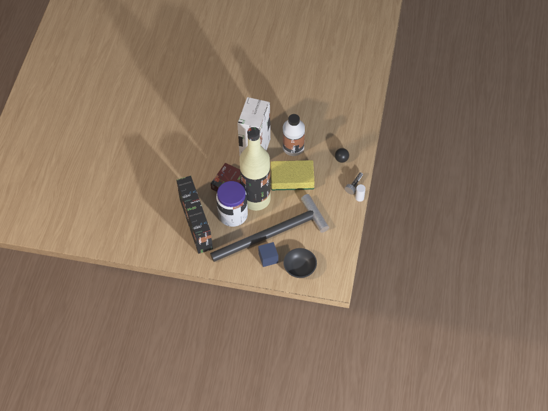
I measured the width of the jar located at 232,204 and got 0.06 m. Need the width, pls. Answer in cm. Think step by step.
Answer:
Actual span = 6.0 cm (your figure)
So the width is 6.0 cm.
